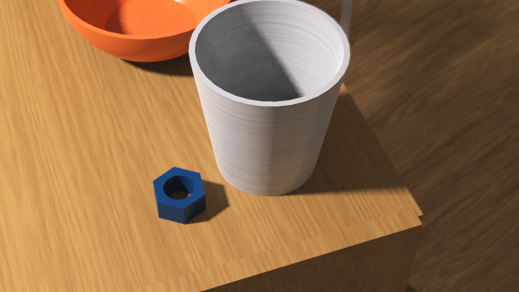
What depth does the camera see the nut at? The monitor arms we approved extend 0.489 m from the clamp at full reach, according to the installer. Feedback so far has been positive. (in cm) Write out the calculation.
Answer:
Actual size ≈ 2.6 cm
Opposite edges: (155, 200), (204, 190)
Apparent size = √((204 - 155)² + (200 - 190)²) = 50 px
Focal length ≈ 920 px
Depth = focal length · actual size / apparent size = 920 · 2.6 / 50 = 47.8 cm
